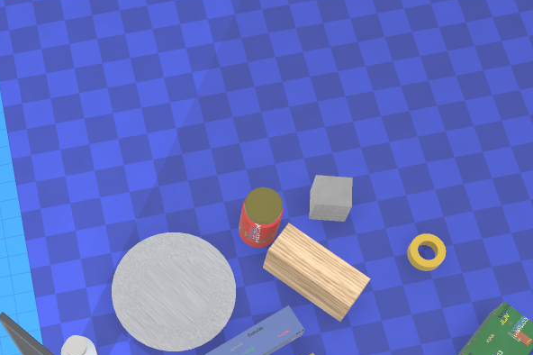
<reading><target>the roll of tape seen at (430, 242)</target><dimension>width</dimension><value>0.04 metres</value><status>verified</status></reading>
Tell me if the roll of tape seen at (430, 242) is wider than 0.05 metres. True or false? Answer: False.
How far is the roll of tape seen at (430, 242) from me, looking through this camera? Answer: The camera is 1.08 metres from the roll of tape seen at (430, 242).
